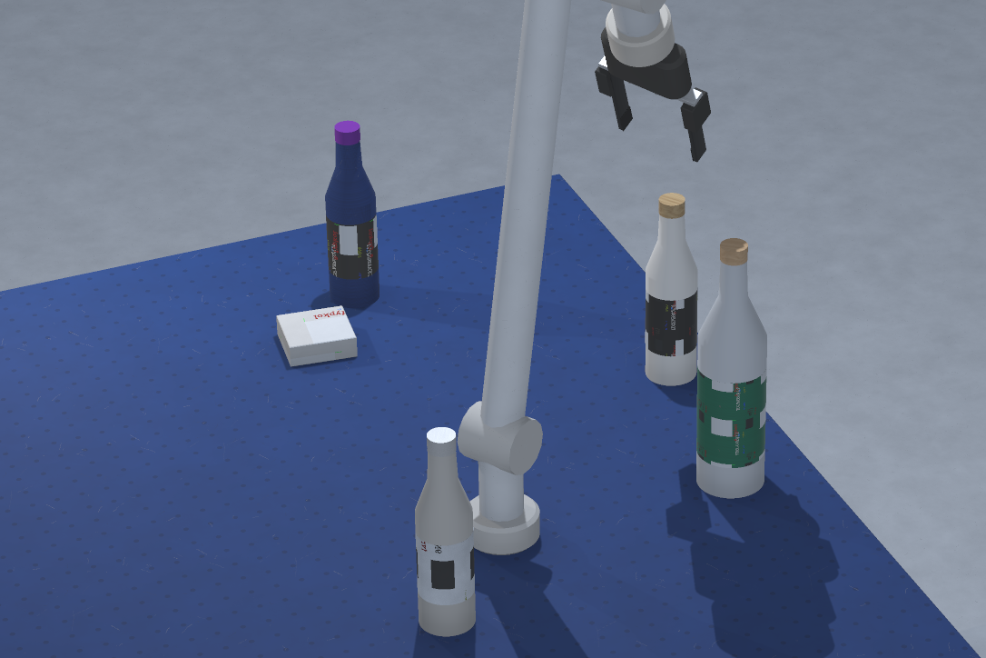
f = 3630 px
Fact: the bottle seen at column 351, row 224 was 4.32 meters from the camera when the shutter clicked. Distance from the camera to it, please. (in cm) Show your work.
Distance ~ 432.0 cm (from the question)
So the depth is 432.0 cm.
